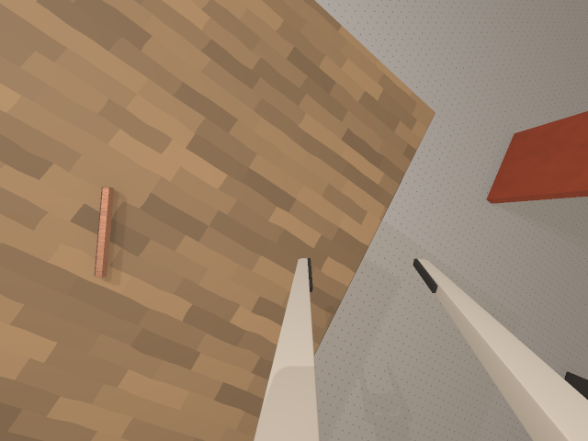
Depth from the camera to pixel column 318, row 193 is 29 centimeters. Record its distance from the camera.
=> It's 29 centimeters.
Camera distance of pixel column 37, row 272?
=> The camera is 21 centimeters from pixel column 37, row 272.
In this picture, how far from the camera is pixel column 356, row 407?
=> 126 centimeters.
